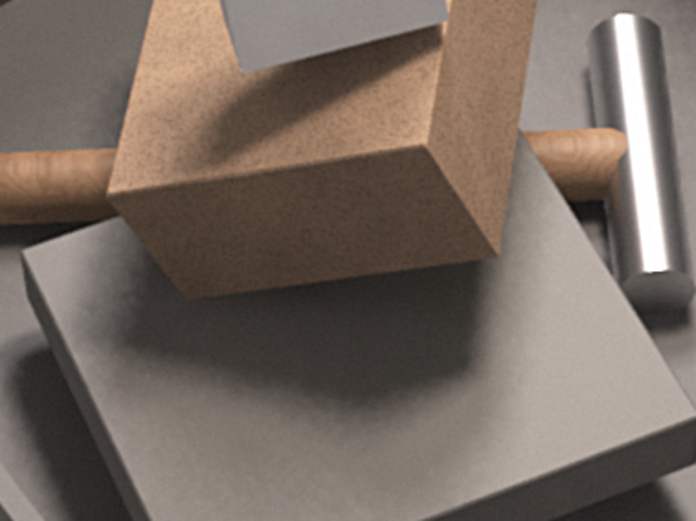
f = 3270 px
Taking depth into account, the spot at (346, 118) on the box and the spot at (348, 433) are 102 mm apart.
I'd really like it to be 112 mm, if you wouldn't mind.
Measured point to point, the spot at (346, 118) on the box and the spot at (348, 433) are 102 mm apart.
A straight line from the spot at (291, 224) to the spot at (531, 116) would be 169 mm long.
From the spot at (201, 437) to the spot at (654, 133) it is 203 mm.
